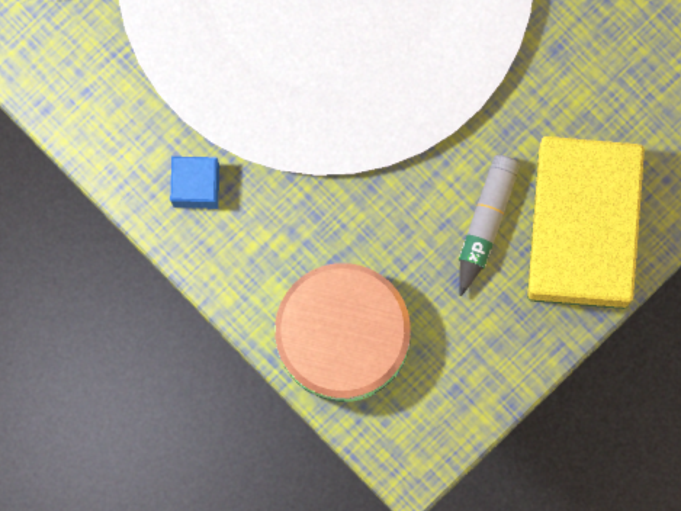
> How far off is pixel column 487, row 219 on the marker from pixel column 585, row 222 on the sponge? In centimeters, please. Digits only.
6
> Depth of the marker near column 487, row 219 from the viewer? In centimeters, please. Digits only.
172
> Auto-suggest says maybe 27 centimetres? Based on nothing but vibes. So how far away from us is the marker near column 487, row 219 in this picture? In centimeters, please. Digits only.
172
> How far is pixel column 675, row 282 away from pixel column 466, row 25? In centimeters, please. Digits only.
67
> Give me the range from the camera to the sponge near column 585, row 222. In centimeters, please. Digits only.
170
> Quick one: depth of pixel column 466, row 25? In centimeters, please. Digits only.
175
